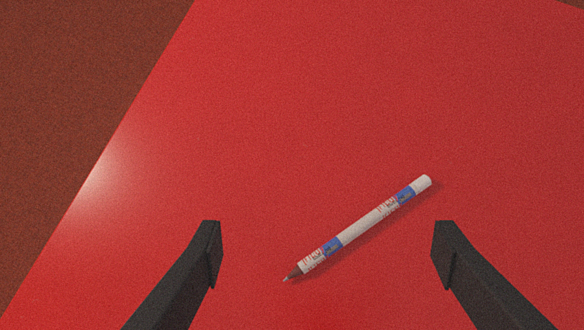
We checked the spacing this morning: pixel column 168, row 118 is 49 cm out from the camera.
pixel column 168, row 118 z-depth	49 cm
